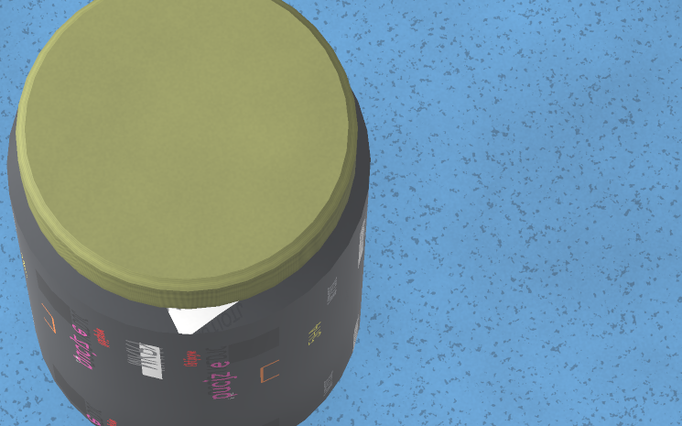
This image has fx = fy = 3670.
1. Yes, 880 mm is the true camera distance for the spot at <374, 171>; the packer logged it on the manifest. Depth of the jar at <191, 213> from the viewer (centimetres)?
75.2 cm
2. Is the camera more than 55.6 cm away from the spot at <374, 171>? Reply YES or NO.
YES
